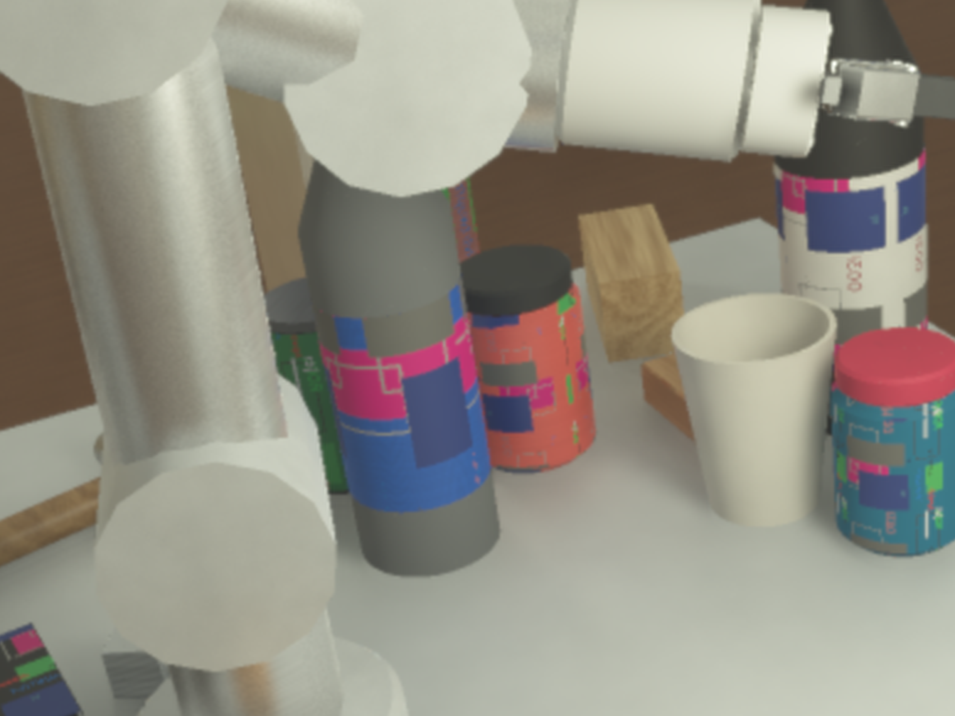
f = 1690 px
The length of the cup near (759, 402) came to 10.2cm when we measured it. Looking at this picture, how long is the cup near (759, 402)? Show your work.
True span: about 10.2 cm (as stated)
Answer: 10.2 cm
